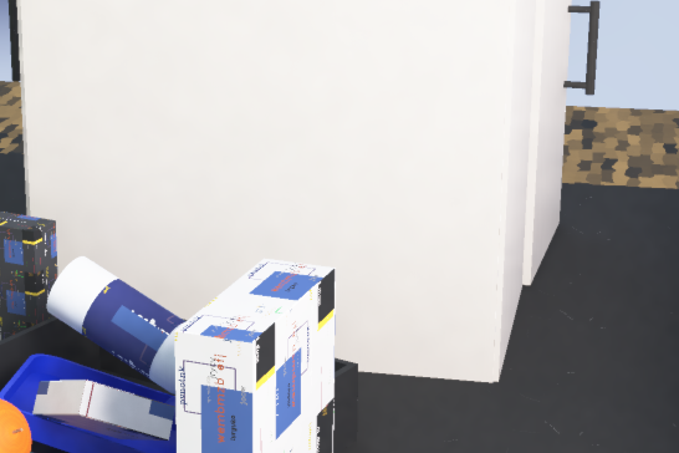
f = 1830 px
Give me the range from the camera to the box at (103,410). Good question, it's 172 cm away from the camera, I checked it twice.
The camera depth at the box at (103,410) is 172 cm.

